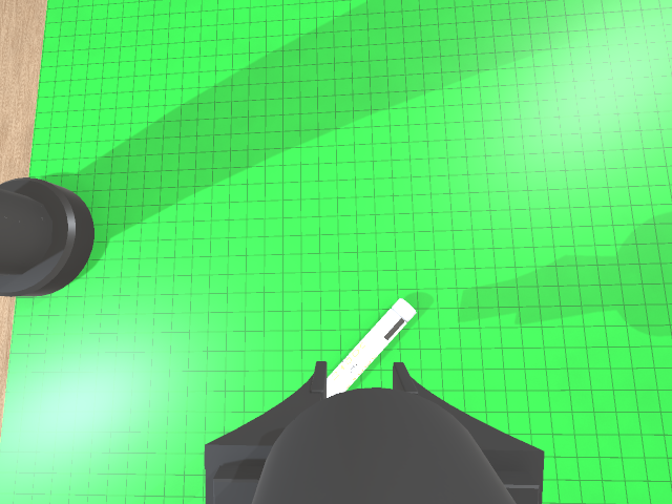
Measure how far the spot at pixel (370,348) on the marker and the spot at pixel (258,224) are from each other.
12.2 centimetres
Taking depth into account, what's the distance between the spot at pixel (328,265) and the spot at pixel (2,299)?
149.9 centimetres
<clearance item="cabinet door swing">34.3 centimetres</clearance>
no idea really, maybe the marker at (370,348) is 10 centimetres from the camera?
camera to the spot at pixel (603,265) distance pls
22.4 centimetres
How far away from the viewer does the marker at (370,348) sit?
21.3 centimetres
